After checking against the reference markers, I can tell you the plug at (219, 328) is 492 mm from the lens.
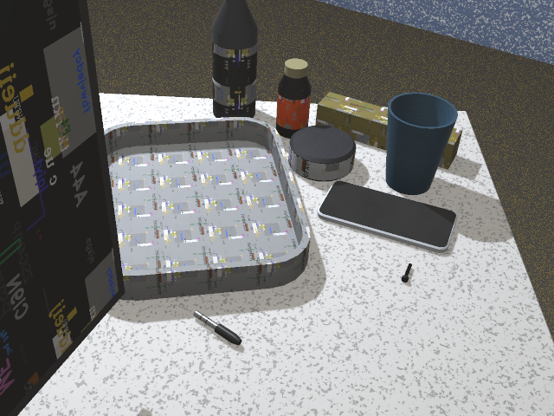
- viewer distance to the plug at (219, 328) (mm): 492
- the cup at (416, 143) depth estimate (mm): 593
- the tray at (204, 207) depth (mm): 605
